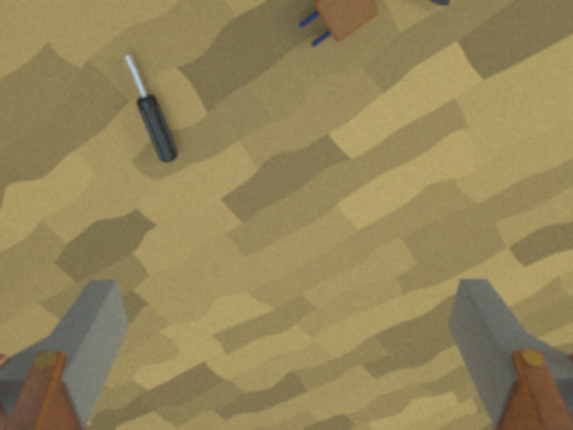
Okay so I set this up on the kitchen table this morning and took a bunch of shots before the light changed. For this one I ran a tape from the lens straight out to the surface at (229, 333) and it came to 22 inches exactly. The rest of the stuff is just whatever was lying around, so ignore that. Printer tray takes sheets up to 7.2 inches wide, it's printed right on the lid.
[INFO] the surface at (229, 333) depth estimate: 22 inches
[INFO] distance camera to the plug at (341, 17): 13.6 inches
